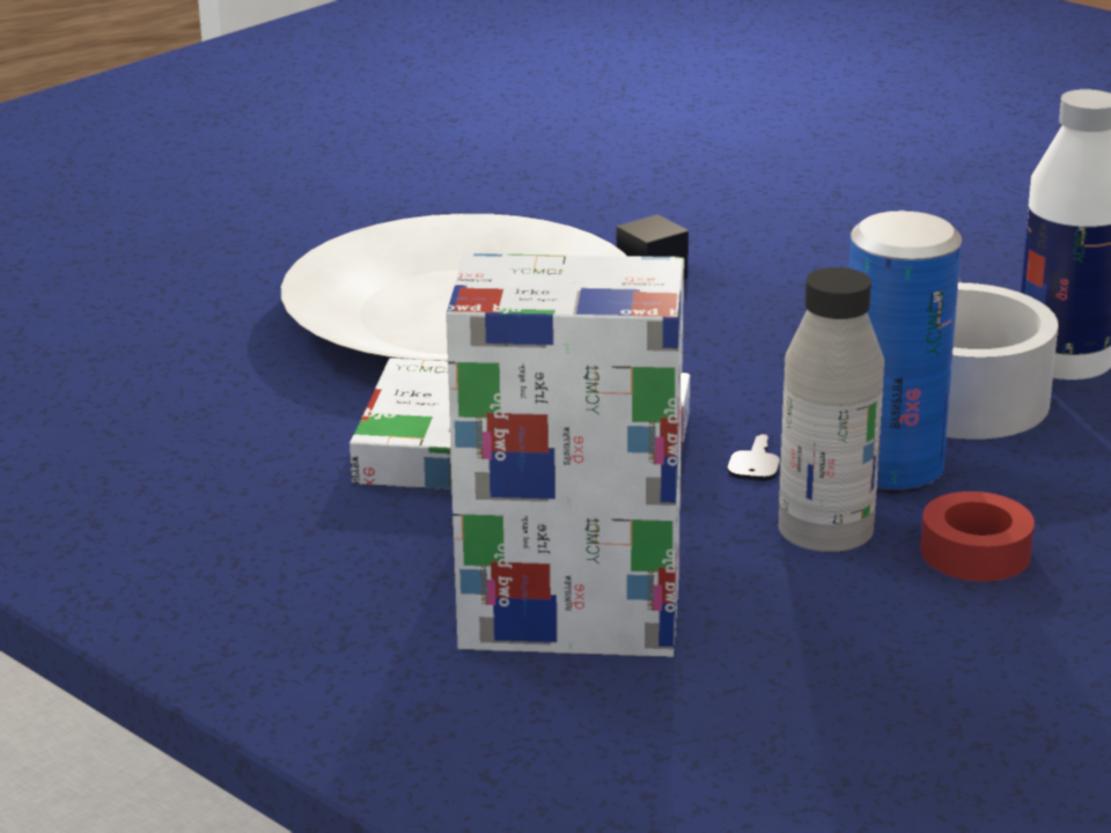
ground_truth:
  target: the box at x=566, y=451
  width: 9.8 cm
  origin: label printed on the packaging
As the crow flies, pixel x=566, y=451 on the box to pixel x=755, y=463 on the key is 22 cm.
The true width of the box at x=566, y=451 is 9.8 cm.
